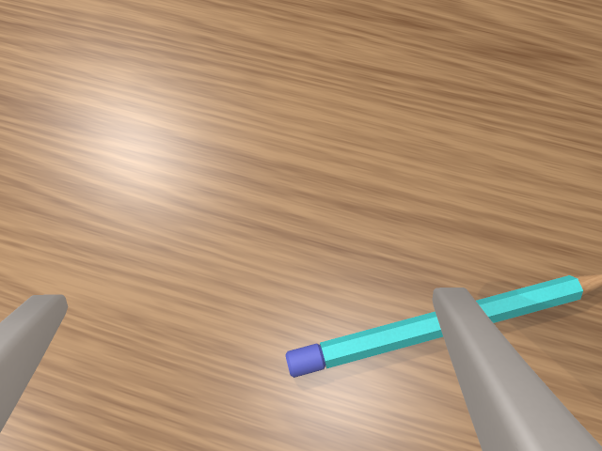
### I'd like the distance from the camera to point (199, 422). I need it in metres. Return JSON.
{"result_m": 0.17}

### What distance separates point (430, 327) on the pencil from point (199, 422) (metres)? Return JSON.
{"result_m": 0.084}

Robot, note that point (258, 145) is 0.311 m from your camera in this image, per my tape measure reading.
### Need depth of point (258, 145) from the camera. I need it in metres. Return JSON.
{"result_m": 0.311}

